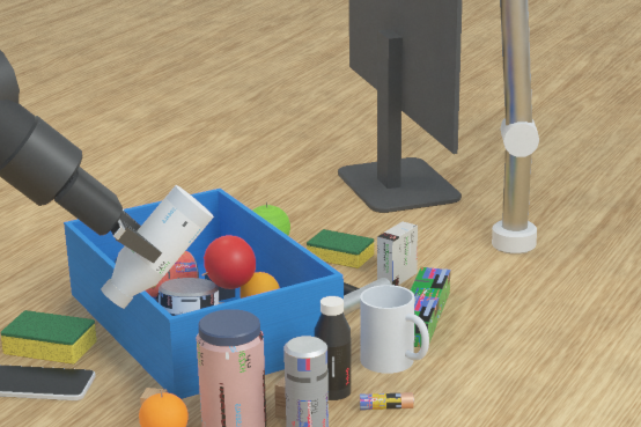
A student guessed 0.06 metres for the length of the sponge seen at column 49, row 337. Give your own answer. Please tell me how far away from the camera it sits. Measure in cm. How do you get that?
Real span ~ 12.8 cm
Endpoints: (3, 330), (94, 343)
Apparent span = sqrt((94 - 3)**2 + (343 - 330)**2) = 92 px
Focal length ~ 1420 px
Depth = focal length * real span / apparent span = 1420 * 12.8 / 92 = 197.6 cm
